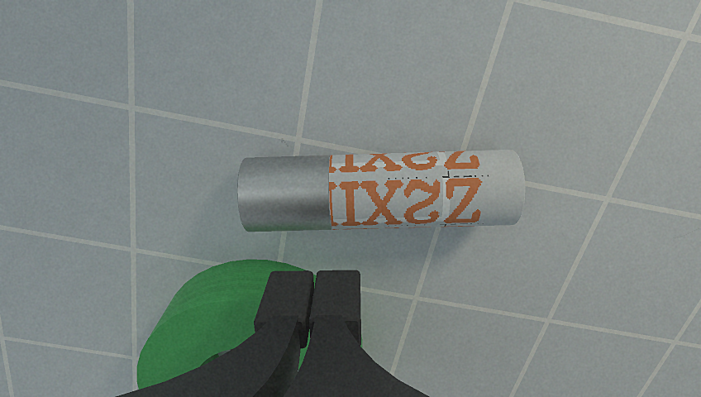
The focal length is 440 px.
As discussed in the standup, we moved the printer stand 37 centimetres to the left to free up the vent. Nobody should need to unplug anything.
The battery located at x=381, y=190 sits 9.8 centimetres from the camera.
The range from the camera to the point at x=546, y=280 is 12.9 centimetres.
